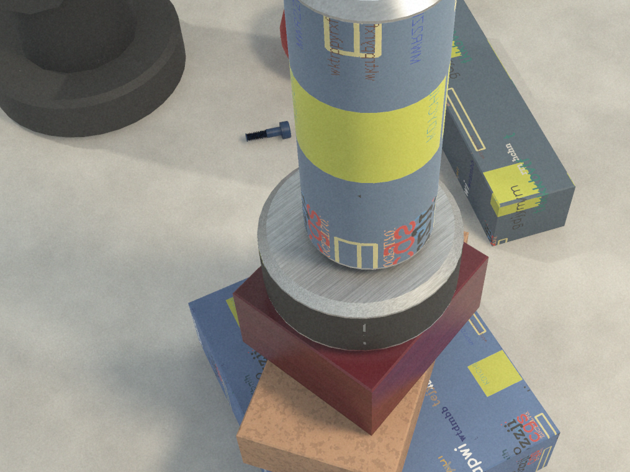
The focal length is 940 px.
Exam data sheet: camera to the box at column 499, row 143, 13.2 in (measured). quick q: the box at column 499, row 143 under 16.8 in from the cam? yes
